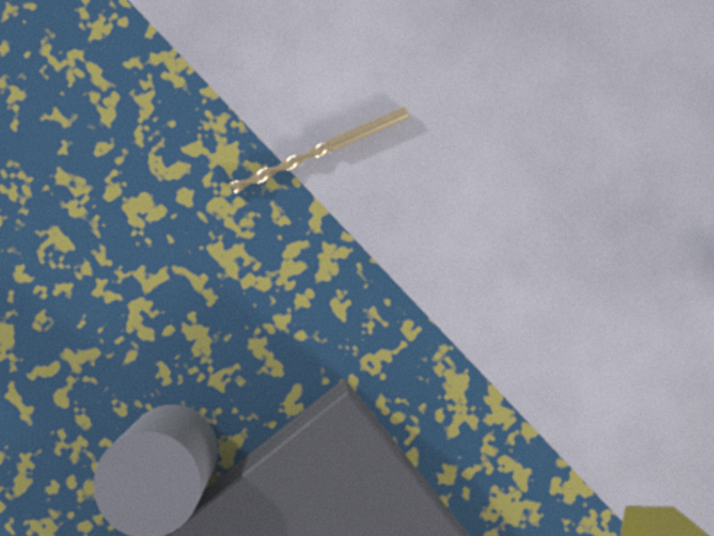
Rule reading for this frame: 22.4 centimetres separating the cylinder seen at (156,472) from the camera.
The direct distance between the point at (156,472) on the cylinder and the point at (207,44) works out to 13.9 centimetres.
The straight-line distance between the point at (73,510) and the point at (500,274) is 16.4 centimetres.
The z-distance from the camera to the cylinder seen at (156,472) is 22.4 centimetres.
